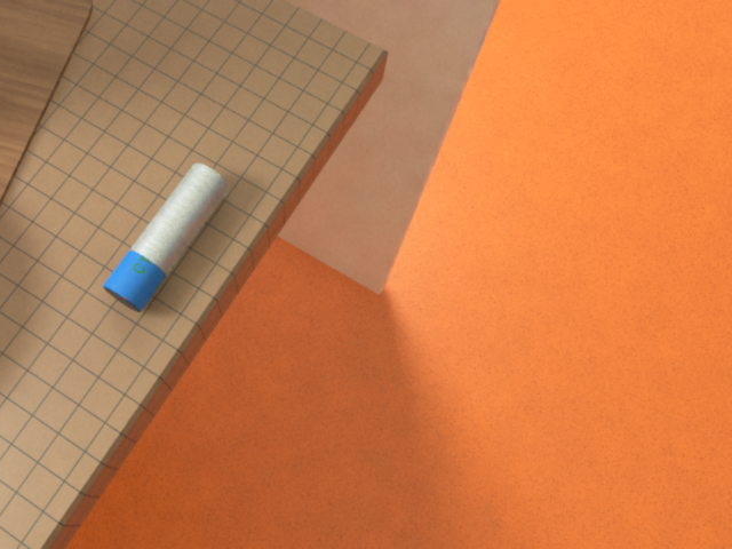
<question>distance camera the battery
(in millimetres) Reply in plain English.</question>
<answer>It's about 287 mm away.</answer>
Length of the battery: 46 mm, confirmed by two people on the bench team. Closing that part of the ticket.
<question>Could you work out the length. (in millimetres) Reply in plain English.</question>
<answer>That's given as 46 mm.</answer>
